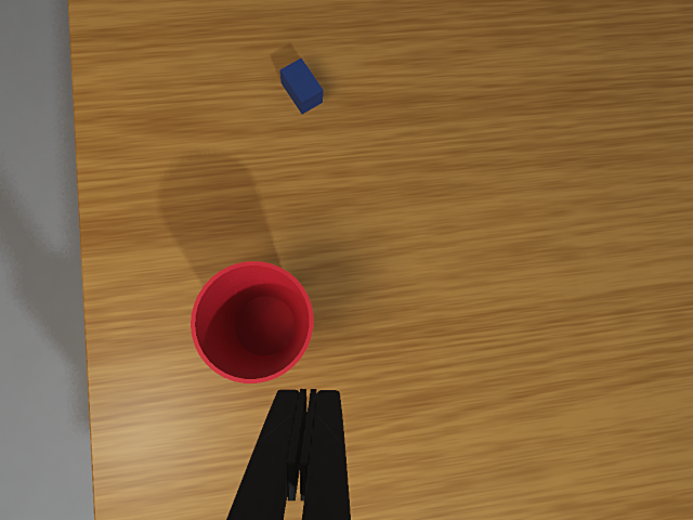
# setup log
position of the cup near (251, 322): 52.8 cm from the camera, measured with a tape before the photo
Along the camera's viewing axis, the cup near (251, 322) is 52.8 cm out.
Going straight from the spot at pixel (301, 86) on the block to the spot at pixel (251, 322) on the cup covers 25.7 cm.
